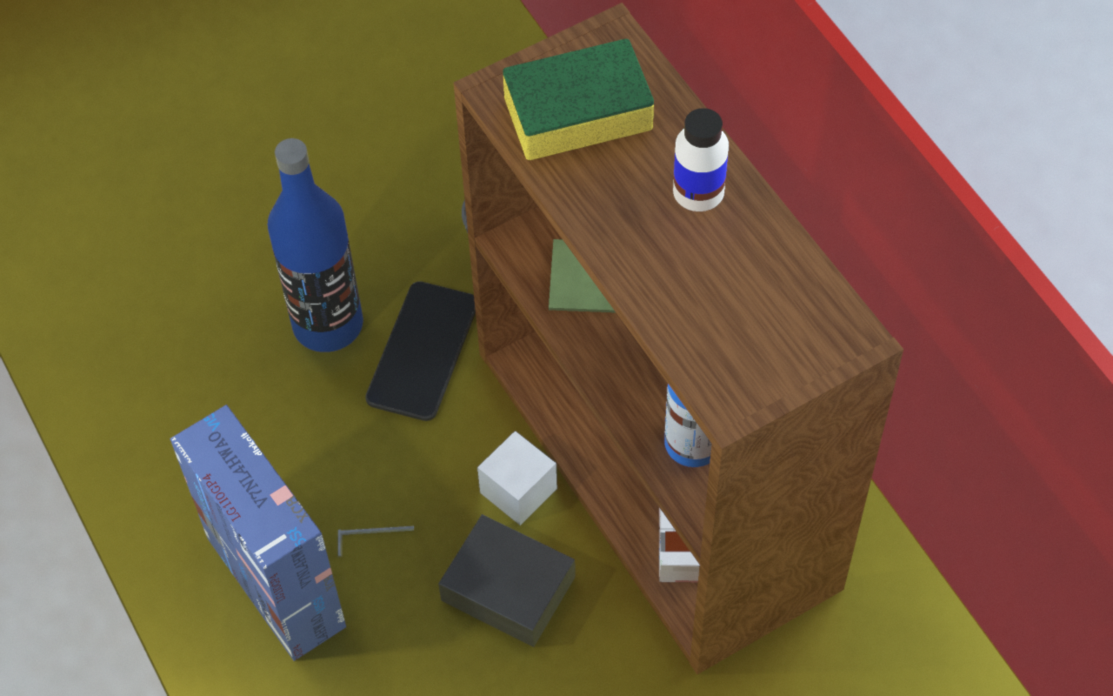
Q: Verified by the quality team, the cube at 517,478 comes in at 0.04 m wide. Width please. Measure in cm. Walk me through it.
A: Actual span = 4.0 cm (given)
There's nothing to calculate: the width is 4.0 cm.
